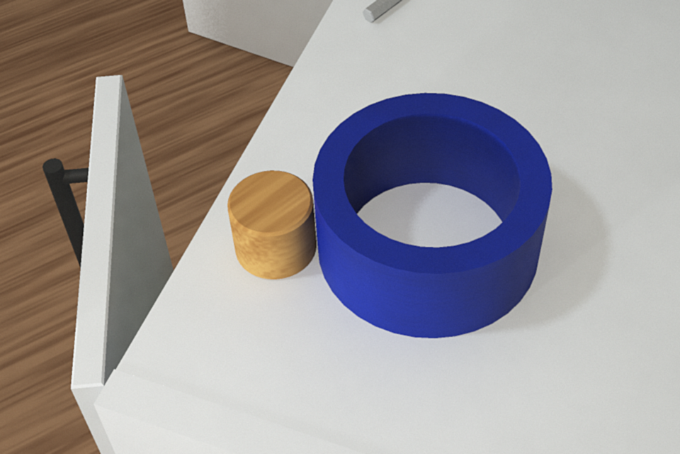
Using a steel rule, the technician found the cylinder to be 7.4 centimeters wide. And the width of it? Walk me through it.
Real span = 7.4 cm, as given
No estimate is needed, so the answer is 7.4 cm.
